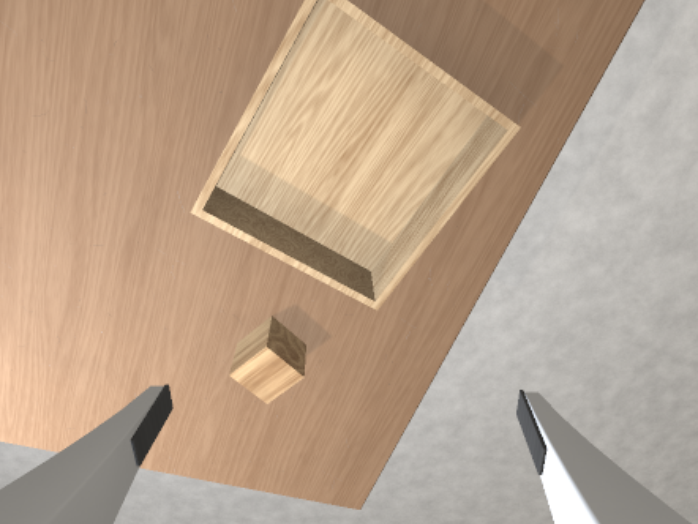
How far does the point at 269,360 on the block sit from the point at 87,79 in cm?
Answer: ~24 centimetres
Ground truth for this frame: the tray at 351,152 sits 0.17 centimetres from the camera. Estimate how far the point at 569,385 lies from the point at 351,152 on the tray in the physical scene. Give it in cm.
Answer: ~147 centimetres
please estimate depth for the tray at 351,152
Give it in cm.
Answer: It looks closer to 37 centimetres, so I'd double-check that 0.17 centimetres.
